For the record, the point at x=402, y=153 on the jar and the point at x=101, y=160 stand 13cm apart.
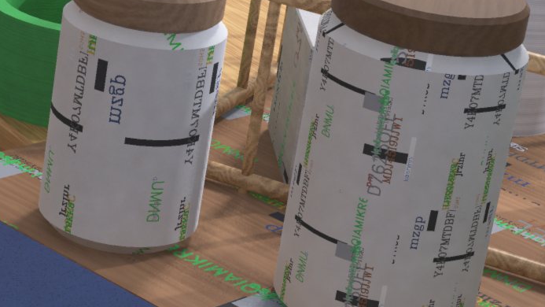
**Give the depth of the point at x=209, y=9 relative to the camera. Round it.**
79cm

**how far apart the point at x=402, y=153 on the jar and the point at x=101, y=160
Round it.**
13cm

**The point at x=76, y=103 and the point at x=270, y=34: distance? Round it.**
11cm

